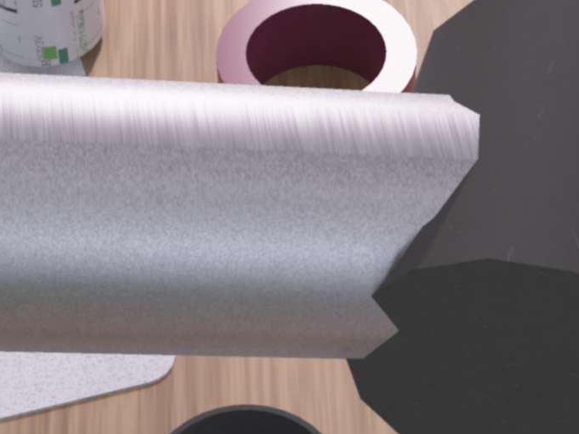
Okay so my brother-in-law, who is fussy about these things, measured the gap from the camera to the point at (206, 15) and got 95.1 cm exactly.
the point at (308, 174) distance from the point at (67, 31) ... 53.2 cm
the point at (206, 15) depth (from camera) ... 95.1 cm
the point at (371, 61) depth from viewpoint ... 91.1 cm
